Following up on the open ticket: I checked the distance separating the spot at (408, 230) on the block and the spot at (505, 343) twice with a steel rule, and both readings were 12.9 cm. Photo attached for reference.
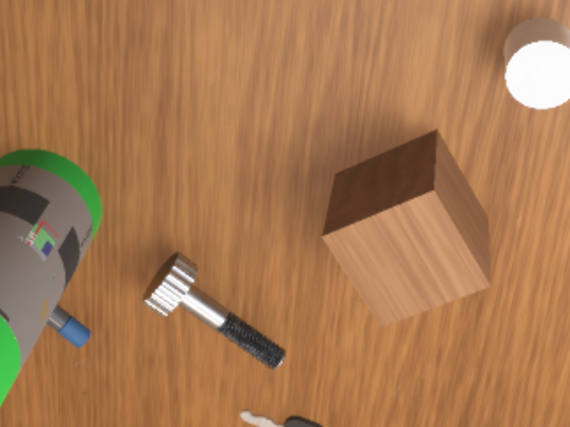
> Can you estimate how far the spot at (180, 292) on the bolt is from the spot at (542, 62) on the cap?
About 21.3 cm
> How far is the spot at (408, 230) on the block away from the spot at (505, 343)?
12.9 cm
